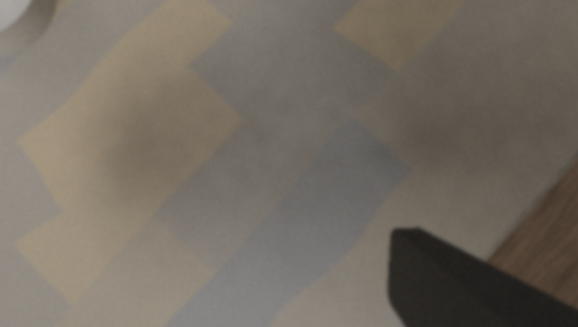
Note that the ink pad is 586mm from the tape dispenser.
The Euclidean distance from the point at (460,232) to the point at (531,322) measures 103mm.
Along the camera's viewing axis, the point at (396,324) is 187mm out.
